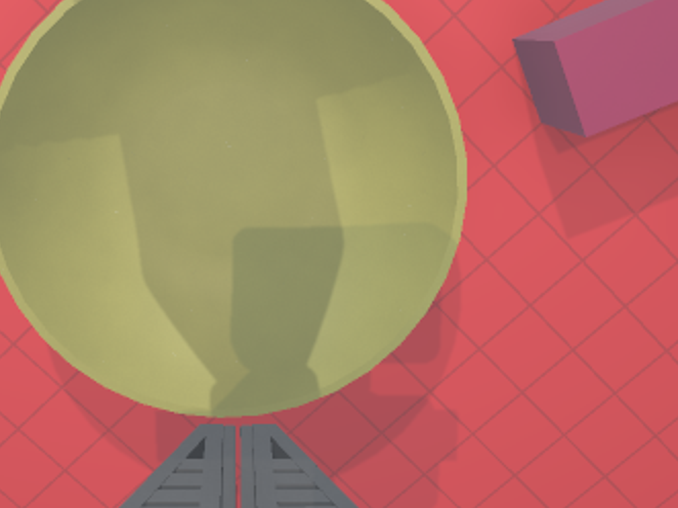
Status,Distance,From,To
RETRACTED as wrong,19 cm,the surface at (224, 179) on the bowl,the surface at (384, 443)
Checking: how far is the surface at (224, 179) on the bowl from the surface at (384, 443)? 12.7 cm
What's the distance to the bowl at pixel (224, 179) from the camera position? 26.1 cm
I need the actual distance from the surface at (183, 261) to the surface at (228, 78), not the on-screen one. 7 cm
